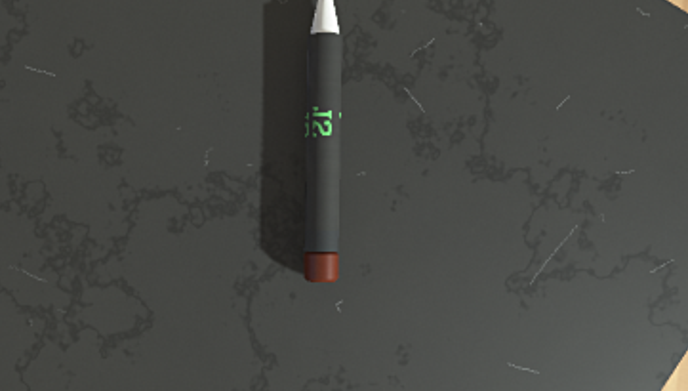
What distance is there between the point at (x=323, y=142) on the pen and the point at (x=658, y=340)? About 0.13 m.
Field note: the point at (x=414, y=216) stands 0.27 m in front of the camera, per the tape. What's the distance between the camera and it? The stated value is 0.27 m.
